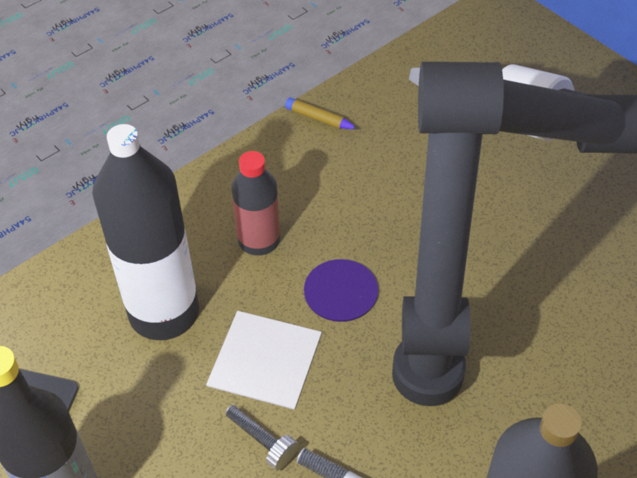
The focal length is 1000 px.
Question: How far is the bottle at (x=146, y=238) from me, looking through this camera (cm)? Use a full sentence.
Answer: The distance between the lens and the bottle at (x=146, y=238) is 105.6 cm.

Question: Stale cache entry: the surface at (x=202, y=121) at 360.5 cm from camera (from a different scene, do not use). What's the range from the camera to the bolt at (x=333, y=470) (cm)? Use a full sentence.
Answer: The range from the camera to the bolt at (x=333, y=470) is 107.8 cm.

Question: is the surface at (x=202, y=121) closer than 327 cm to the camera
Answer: yep

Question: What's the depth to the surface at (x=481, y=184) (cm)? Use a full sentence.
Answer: The distance between the lens and the surface at (x=481, y=184) is 135.9 cm.

